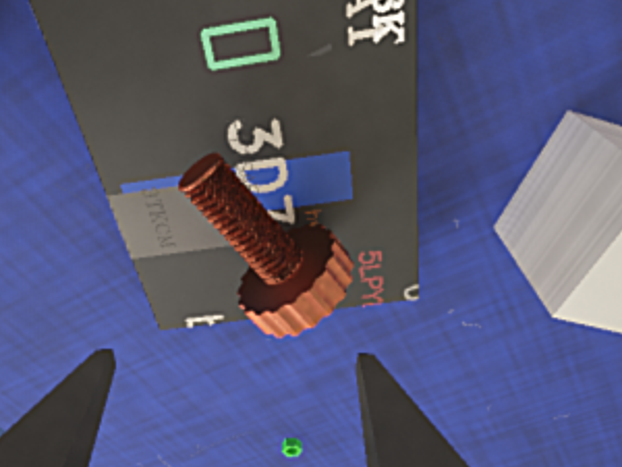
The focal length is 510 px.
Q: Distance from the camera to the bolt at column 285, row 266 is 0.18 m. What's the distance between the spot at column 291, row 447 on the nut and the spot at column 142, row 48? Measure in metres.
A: Roughly 0.26 m
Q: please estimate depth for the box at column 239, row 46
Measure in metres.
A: Roughly 0.164 m
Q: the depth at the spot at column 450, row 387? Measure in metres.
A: Roughly 0.311 m
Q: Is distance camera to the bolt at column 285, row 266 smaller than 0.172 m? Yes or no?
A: No
